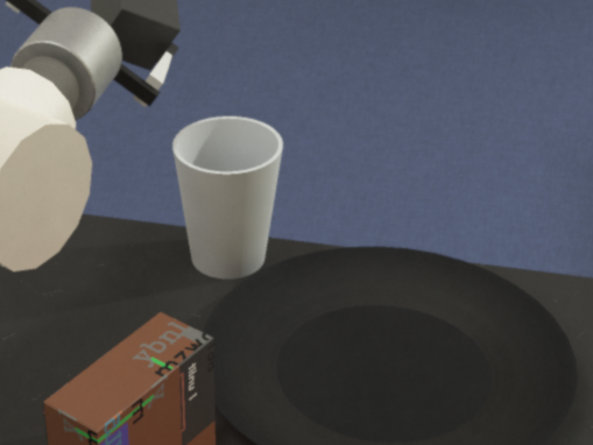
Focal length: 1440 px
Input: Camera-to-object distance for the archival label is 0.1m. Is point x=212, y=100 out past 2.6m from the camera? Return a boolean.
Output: True
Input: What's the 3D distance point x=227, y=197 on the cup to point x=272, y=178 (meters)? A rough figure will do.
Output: 0.04m.
